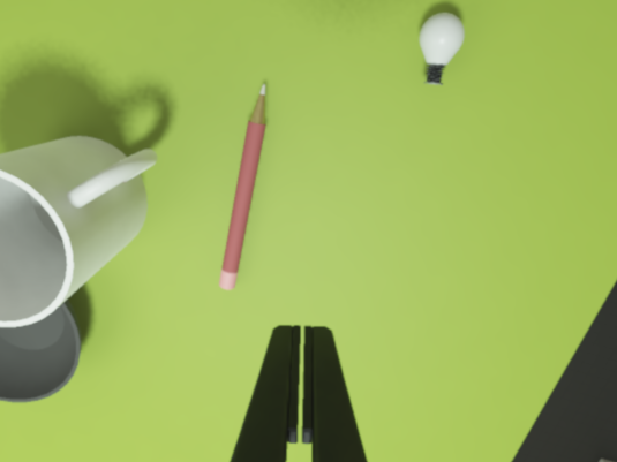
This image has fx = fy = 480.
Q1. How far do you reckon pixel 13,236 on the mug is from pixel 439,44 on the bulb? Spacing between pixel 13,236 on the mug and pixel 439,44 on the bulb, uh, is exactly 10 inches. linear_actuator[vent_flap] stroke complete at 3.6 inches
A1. 10 inches

